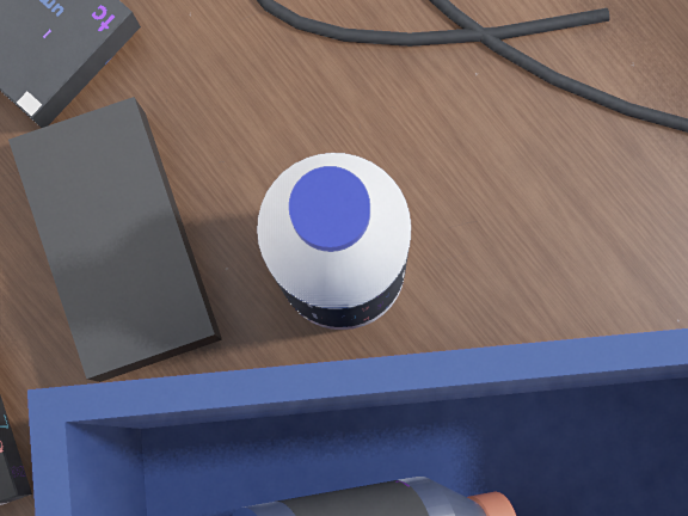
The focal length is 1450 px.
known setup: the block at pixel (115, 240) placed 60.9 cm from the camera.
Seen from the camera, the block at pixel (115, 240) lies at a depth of 60.9 cm.
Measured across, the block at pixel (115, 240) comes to 5.8 cm.
